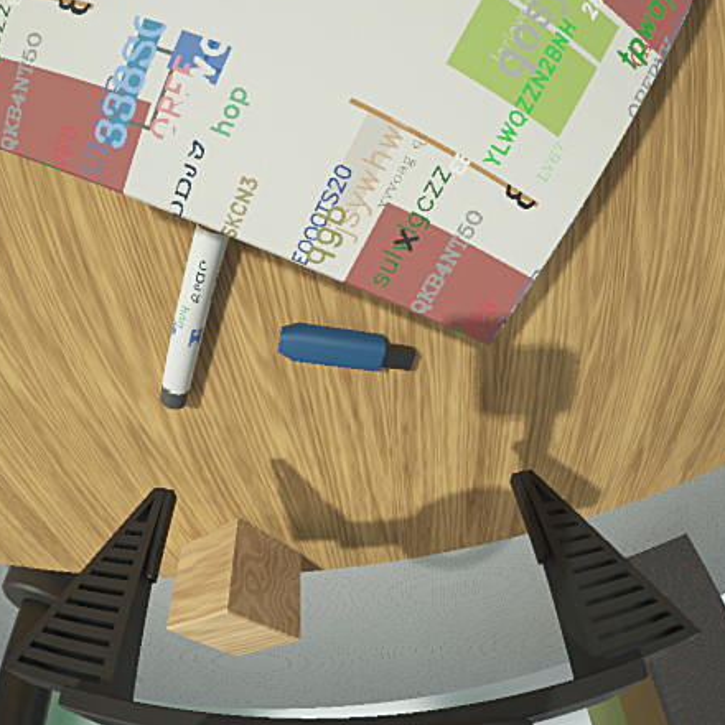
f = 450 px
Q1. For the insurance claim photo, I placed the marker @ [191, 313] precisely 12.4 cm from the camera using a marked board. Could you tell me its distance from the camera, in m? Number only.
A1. 0.124

